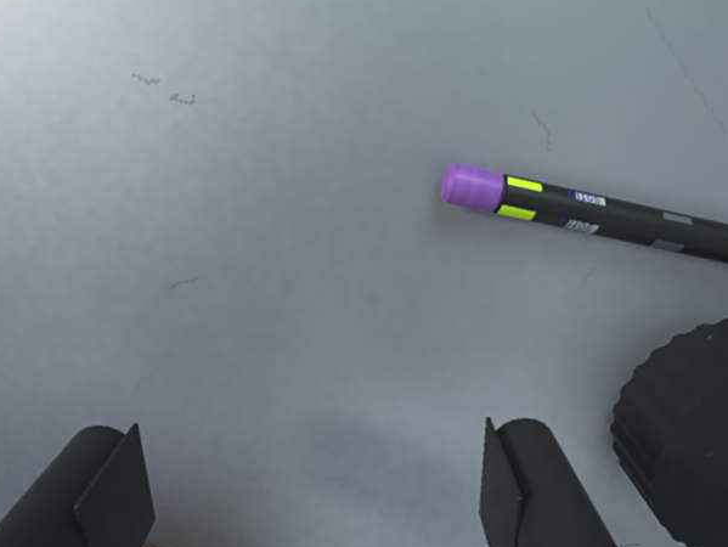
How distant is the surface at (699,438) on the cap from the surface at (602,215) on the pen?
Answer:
Just about 5 centimeters.
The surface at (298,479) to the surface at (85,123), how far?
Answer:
Looks like 9.5 centimeters.
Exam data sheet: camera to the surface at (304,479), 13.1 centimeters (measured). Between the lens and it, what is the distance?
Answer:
It's 13.1 centimeters, as stated.
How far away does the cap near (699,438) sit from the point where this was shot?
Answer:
It's 10.4 centimeters away.
